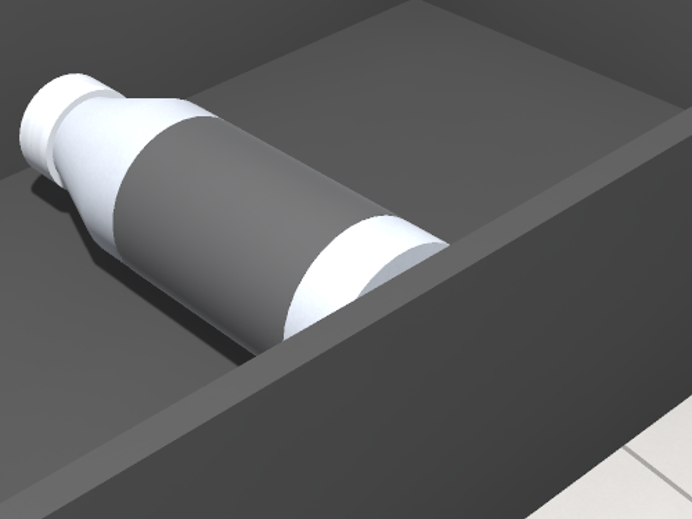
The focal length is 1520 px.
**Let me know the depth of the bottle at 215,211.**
34.9 cm

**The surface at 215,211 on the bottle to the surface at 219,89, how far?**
13.8 cm

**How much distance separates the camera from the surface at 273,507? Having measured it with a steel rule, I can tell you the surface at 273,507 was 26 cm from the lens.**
26 cm

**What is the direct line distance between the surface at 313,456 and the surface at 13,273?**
16 cm

